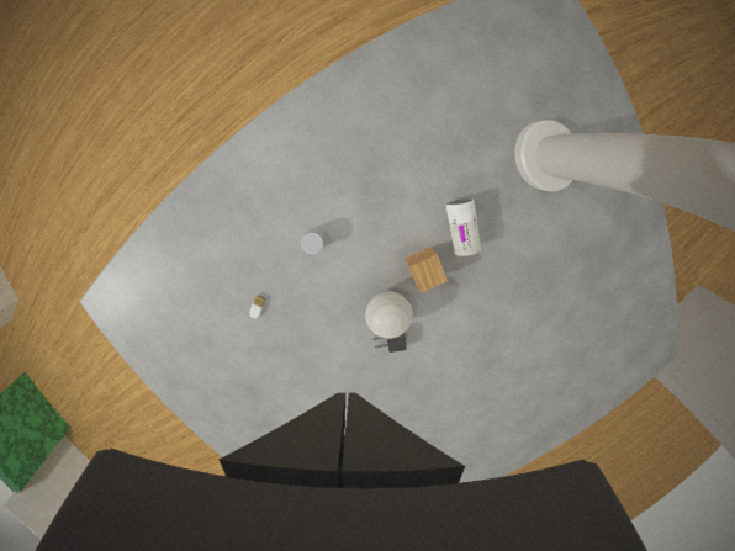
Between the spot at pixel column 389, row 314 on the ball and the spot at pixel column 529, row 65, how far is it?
358 mm.

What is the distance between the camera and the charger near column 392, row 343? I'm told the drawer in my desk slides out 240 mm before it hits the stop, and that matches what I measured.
422 mm.

